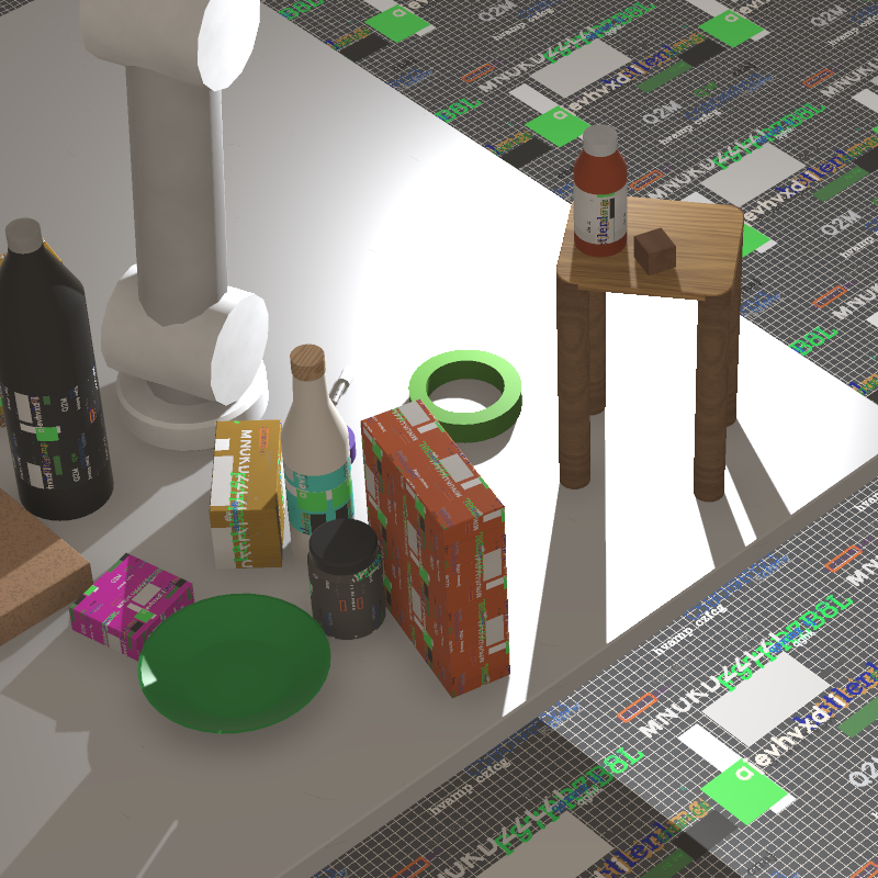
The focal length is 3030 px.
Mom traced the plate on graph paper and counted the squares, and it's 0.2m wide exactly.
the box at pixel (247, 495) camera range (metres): 3.29
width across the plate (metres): 0.2
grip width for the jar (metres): 0.08
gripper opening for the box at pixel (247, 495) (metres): 0.08
